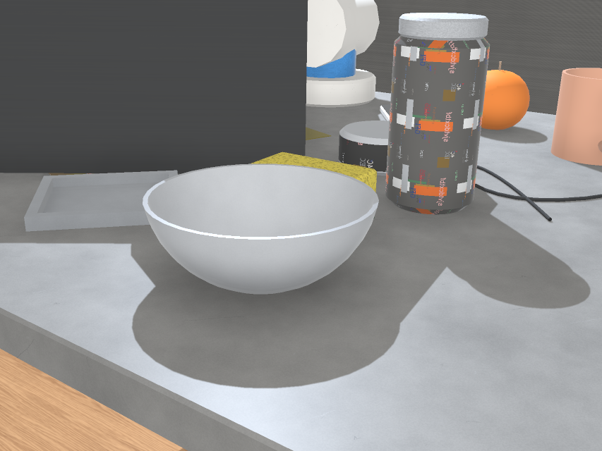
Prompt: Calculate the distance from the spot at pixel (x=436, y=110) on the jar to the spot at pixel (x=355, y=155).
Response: 143 mm

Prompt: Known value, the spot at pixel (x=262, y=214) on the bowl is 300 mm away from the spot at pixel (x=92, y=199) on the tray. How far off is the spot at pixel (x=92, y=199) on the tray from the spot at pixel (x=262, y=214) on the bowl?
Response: 300 mm

